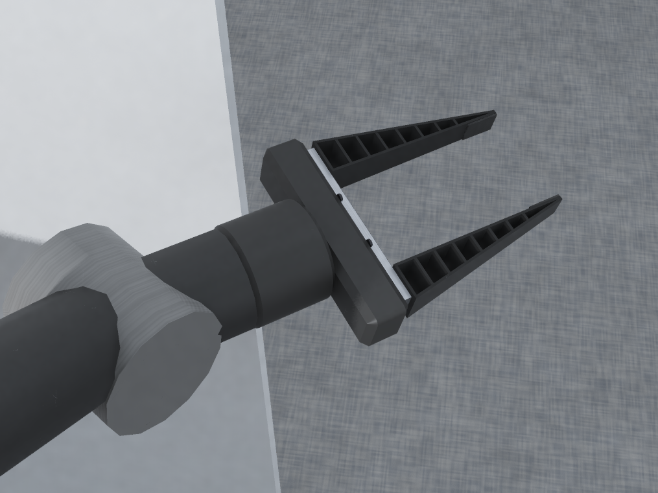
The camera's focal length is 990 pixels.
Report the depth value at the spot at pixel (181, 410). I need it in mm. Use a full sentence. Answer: Seen from the camera, the spot at pixel (181, 410) lies at a depth of 1007 mm.
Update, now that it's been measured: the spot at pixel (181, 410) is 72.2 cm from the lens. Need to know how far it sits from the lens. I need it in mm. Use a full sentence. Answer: The camera is separated from the spot at pixel (181, 410) by 722 mm.
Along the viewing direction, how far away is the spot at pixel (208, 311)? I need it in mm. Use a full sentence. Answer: Measured from the camera, the spot at pixel (208, 311) is 361 mm away.
